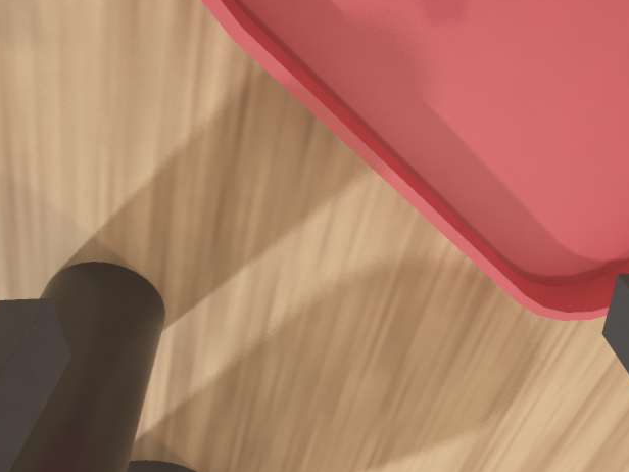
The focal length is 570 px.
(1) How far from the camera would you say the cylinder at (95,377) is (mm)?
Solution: 129
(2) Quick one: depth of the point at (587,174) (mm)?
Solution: 151
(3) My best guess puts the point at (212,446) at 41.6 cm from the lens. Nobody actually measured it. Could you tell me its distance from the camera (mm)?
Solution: 207
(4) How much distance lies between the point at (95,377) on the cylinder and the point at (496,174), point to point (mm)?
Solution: 111
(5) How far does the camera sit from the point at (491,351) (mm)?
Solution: 189
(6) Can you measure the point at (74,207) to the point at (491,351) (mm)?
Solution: 136
